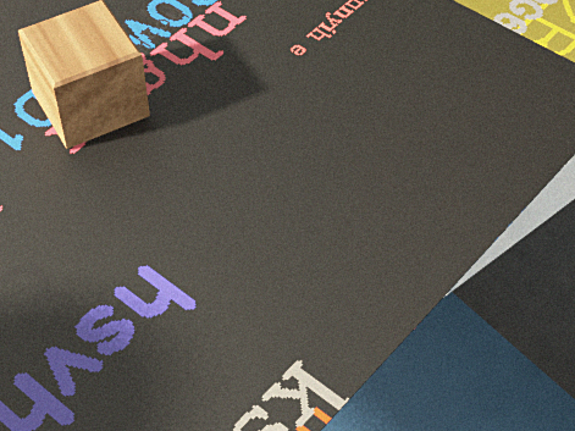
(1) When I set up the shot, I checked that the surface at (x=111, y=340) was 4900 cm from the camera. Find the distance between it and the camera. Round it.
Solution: I think there's been a mix-up: it looks like 30 cm, not 4900 cm.
